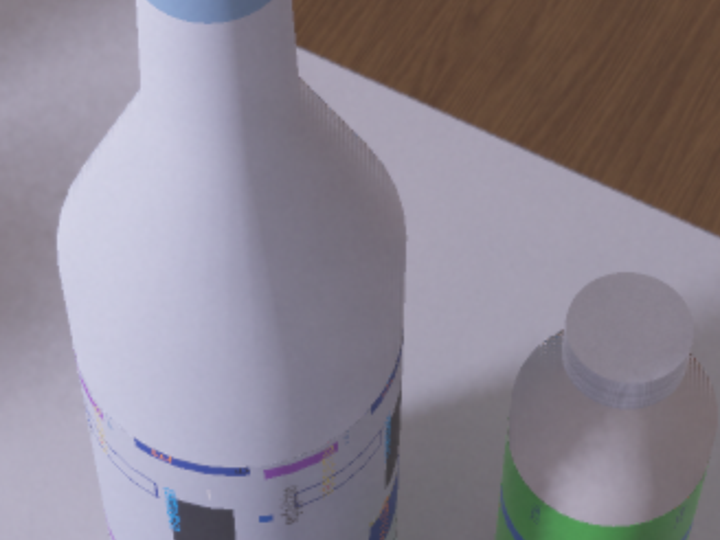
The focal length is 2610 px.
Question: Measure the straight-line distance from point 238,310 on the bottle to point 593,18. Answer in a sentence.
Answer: Between point 238,310 on the bottle and point 593,18, the distance is 1.284 metres.

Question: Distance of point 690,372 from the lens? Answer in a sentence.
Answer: Relative to the camera, point 690,372 sits at a depth of 0.634 metres.

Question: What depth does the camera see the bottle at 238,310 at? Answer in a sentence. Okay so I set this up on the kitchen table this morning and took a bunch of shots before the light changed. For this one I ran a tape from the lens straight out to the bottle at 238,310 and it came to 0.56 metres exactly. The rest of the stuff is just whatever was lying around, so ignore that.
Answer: The depth of the bottle at 238,310 is 0.56 metres.

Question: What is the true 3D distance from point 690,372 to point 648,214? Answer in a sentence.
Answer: Taking depth into account, point 690,372 and point 648,214 are 0.17 metres apart.

